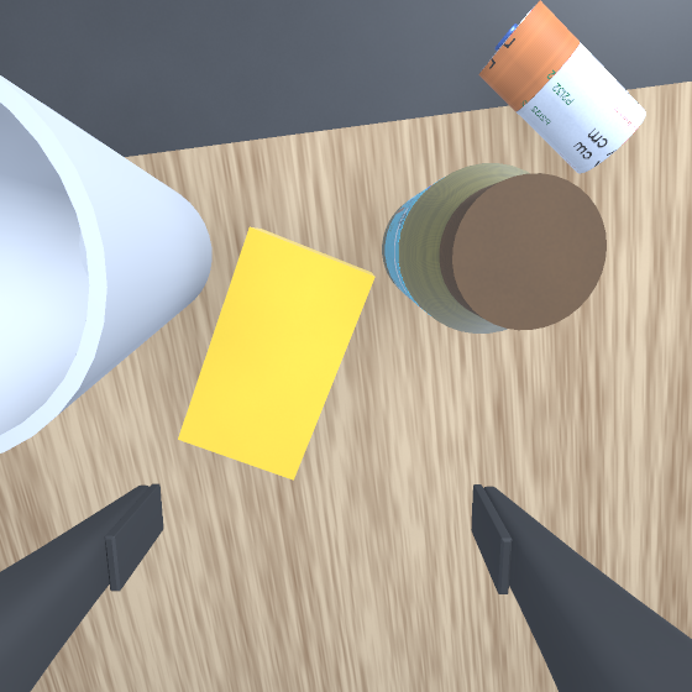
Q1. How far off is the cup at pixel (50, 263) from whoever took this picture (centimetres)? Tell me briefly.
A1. Its depth is about 16.3 cm.

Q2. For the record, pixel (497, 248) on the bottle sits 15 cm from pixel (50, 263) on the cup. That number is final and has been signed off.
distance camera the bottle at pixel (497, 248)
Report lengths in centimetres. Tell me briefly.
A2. 9.1 cm.

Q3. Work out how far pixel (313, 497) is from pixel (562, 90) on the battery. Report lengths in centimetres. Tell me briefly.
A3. It comes to 17.7 cm.

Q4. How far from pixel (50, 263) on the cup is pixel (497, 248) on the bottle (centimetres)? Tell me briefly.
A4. It comes to 15 cm.

